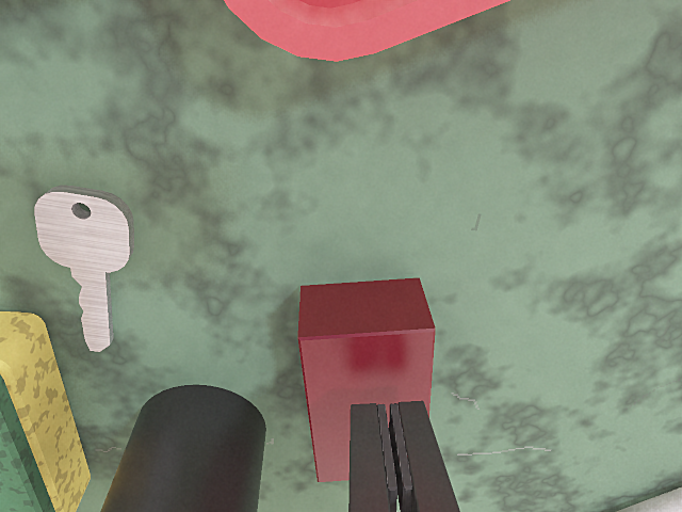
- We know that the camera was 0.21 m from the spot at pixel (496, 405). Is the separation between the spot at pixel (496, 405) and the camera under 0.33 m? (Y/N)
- Y
